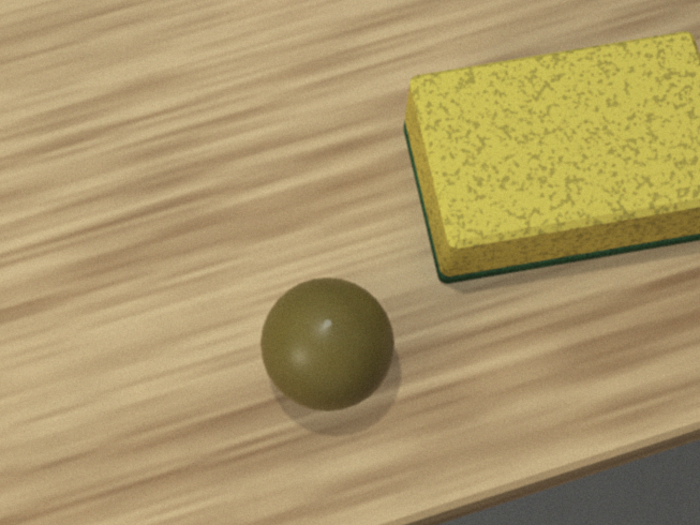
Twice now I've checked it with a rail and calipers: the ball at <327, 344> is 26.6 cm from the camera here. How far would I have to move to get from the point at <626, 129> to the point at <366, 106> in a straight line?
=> Around 7 cm.
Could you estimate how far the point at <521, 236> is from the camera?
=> Around 28.3 cm.
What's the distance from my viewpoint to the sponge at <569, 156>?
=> Around 28.9 cm.
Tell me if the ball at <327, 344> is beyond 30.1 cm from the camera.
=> No.
